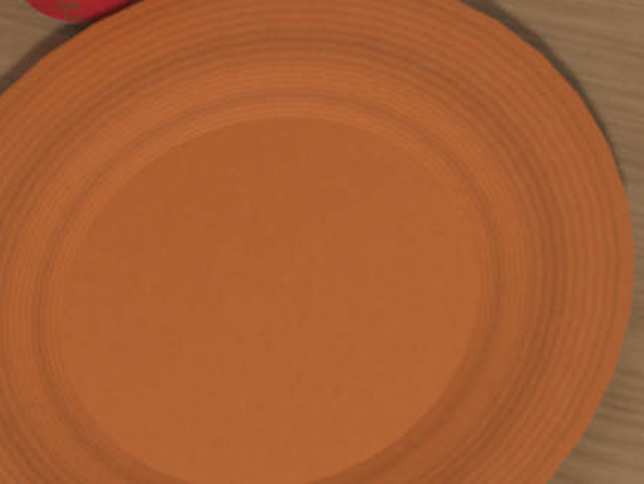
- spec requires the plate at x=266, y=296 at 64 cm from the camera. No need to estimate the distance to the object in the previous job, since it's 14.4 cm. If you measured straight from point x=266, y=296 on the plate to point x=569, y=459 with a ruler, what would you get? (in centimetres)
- 11.4 cm
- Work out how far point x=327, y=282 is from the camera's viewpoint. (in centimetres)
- 114.2 cm
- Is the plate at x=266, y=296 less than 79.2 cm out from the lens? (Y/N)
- N
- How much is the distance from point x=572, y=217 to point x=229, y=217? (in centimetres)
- 11.4 cm
